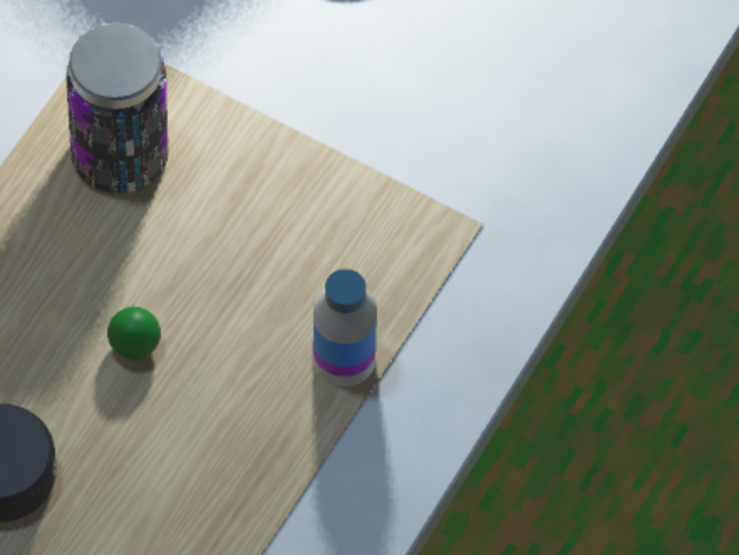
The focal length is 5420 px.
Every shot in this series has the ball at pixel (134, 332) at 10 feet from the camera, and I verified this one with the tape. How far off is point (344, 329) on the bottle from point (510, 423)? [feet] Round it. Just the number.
3
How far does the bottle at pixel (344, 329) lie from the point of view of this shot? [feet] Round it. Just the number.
10
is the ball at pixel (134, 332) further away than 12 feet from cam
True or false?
False
